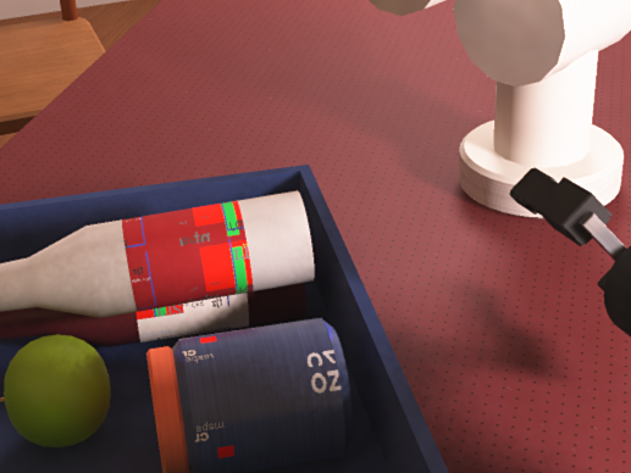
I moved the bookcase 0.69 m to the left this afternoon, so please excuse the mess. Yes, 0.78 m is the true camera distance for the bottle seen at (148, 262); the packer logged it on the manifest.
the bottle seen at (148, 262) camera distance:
0.78 m.
